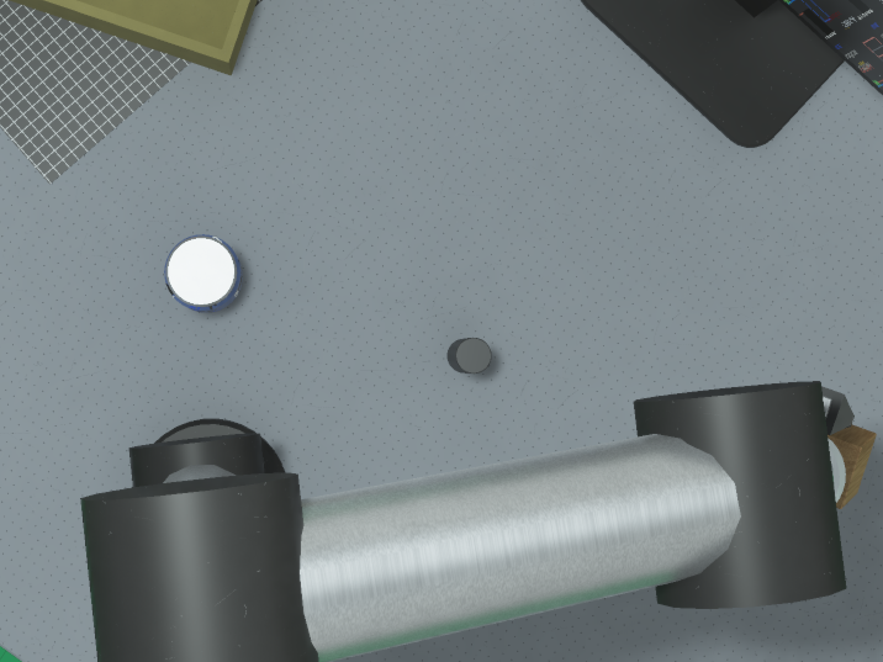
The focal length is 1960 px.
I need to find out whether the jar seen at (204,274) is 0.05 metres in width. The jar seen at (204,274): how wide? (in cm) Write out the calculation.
Depth ~ 159.0 cm
Edges: (175, 245), (231, 301)
Apparent size = sqrt((231 - 175)**2 + (301 - 245)**2) = 79 px
Real size = depth * apparent size / focal length = 159.0 * 79 / 1960 = 6.4 cm
